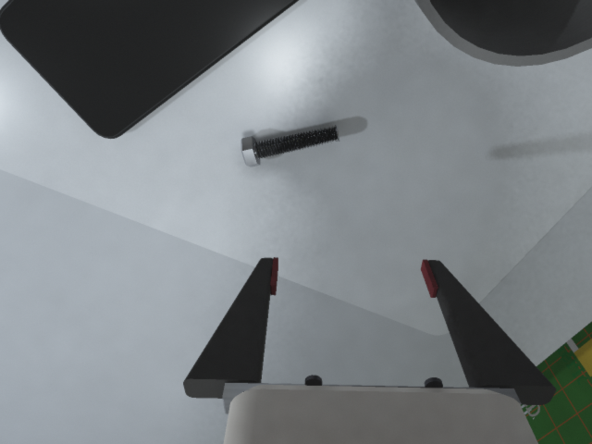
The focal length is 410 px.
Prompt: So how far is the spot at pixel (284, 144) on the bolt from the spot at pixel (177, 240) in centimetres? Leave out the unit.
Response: 10.5

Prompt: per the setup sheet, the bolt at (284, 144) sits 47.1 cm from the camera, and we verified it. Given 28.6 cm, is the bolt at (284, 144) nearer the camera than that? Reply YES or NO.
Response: NO

